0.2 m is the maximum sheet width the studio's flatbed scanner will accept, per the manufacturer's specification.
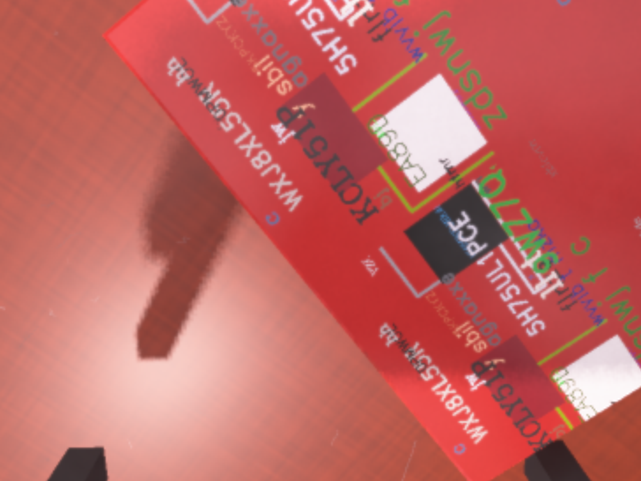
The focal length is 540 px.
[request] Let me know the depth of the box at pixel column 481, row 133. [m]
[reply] 0.09 m
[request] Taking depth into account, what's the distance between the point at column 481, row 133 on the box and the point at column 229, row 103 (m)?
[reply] 0.04 m
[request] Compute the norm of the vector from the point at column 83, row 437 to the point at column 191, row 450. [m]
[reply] 0.03 m
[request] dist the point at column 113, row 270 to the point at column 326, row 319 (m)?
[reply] 0.06 m
